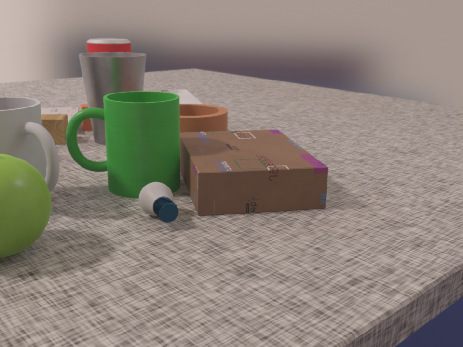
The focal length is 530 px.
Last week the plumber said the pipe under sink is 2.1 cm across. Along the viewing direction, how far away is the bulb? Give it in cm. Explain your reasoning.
True size: about 2.8 cm
Edge pixels: (153, 215), (167, 186)
Size in the image = sqrt((167 - 153)^2 + (215 - 186)^2) = 32 px
Depth = focal length * true size / size in the image = 530 * 2.8 / 32 = 46.4 cm
